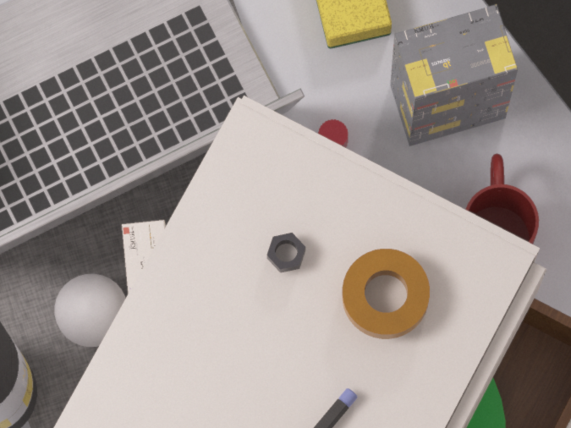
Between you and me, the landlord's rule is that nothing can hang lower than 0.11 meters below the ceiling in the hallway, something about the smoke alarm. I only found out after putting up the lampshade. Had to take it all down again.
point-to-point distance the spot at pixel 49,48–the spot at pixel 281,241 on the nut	0.61 meters
